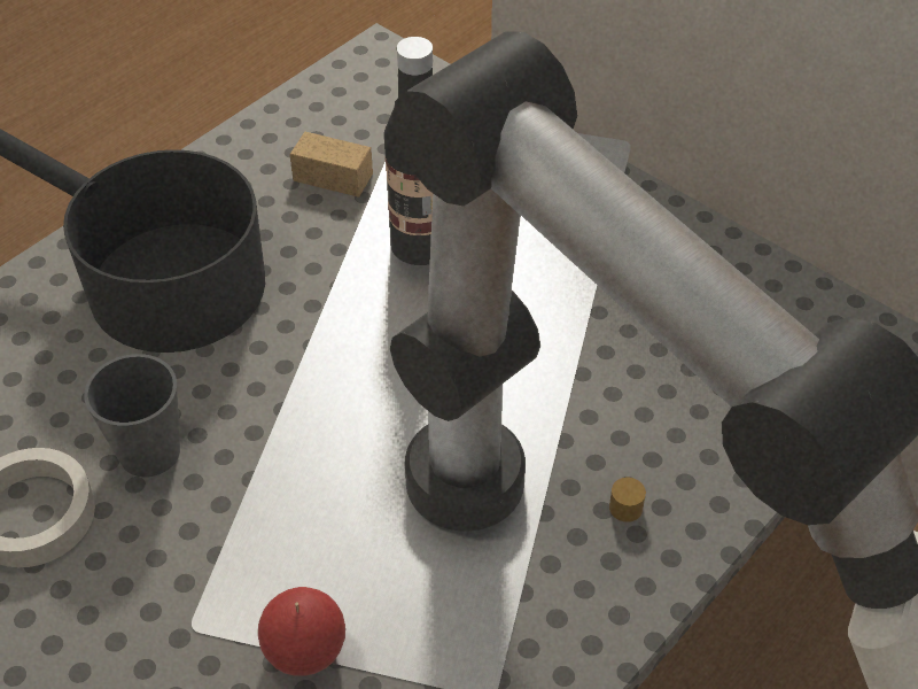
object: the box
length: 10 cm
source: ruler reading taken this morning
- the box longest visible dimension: 10 cm
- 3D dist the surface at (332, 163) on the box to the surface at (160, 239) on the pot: 22 cm
